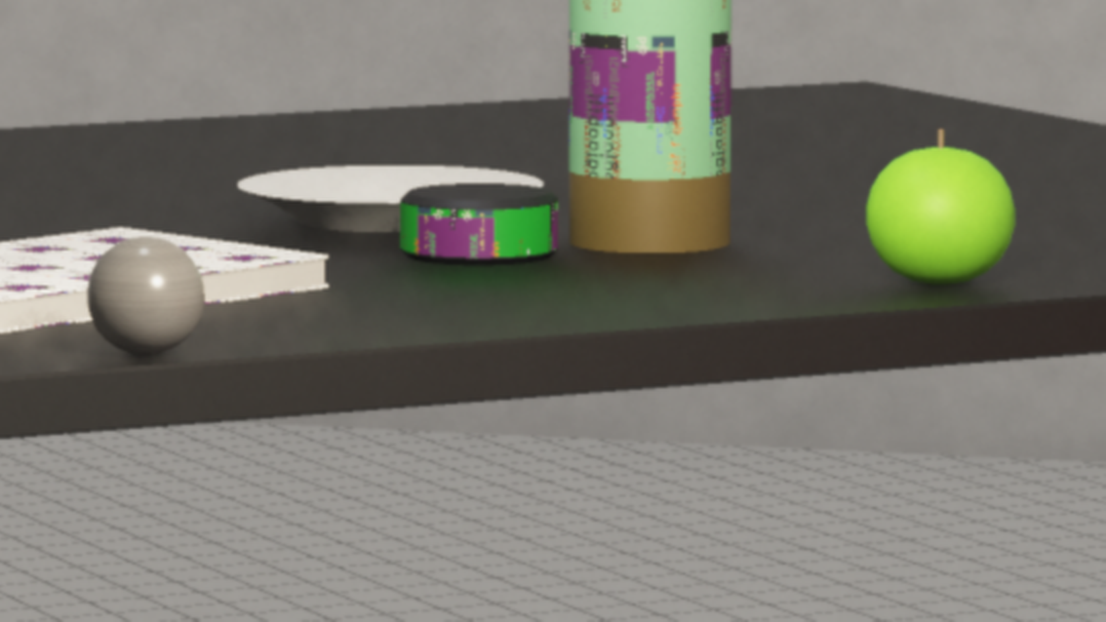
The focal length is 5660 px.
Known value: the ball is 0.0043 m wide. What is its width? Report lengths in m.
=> 0.0043 m can't be right. It looks like about 0.06 m.
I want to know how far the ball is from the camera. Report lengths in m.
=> Its depth is about 2.68 m.
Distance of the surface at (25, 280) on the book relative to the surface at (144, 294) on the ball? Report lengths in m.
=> Looks like 0.18 m.
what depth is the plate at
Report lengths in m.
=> Roughly 3.26 m.
